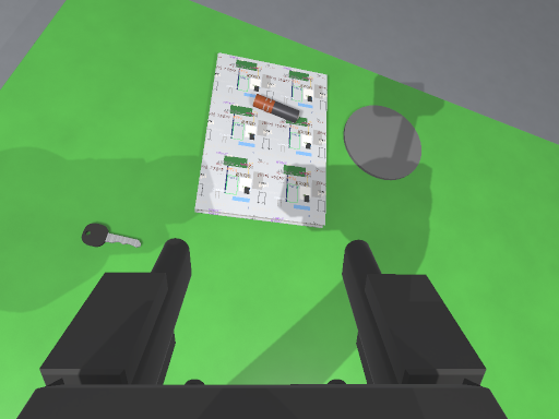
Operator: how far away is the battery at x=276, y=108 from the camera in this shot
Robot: 38.4 cm
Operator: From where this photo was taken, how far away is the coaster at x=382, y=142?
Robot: 42.5 cm
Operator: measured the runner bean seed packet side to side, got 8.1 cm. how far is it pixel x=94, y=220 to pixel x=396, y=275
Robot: 28.9 cm
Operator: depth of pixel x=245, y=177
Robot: 36.3 cm
